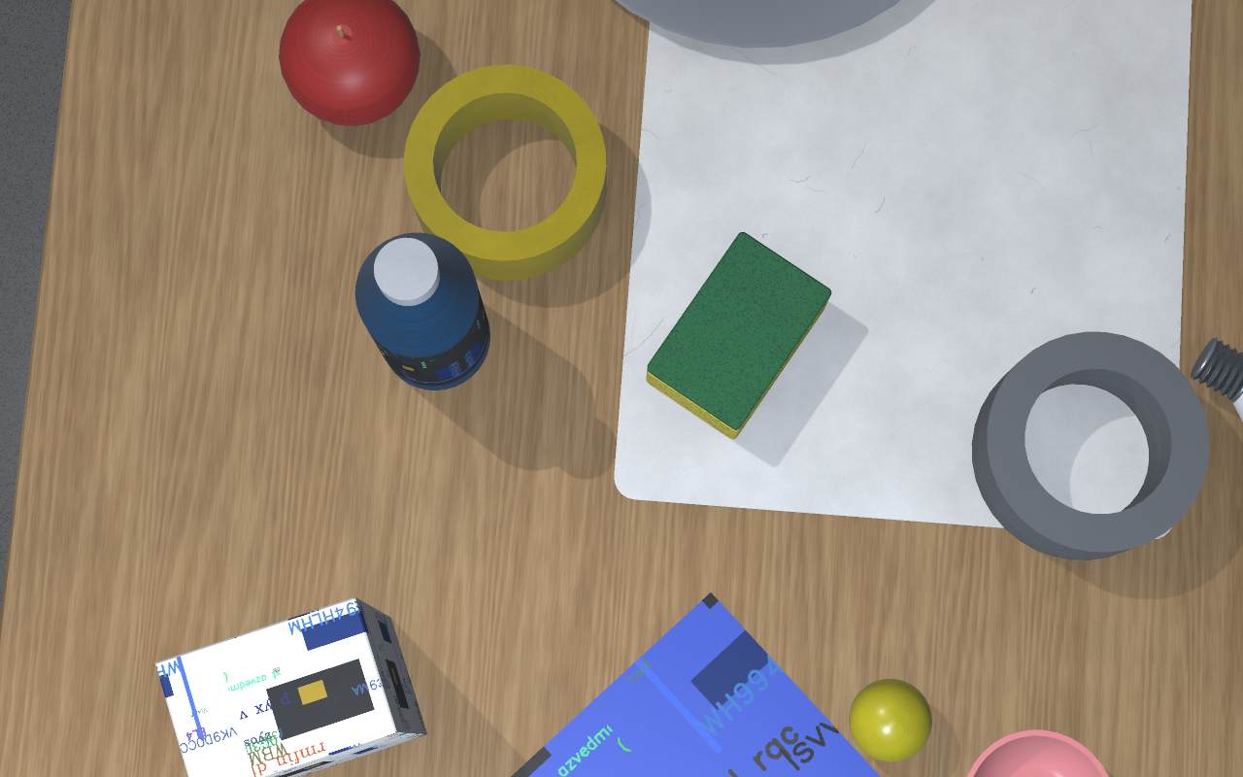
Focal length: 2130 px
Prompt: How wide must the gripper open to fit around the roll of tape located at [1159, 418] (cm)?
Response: ~12.2 cm

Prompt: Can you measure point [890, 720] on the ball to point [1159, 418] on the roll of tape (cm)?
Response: ~21.3 cm

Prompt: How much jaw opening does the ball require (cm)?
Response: ~4.2 cm

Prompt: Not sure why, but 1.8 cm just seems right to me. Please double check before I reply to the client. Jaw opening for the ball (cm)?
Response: ~4.2 cm

